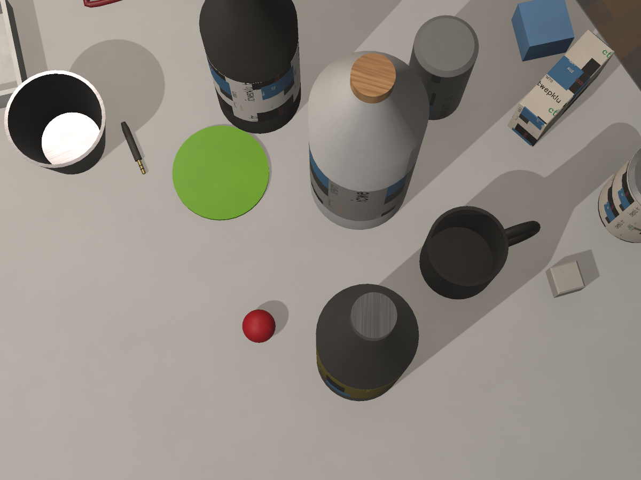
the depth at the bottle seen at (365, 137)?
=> ~35 in.
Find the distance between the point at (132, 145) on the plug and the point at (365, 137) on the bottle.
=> ~13 in.
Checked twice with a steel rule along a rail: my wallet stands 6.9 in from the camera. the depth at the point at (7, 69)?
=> ~46 in.
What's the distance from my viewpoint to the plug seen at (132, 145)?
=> ~45 in.
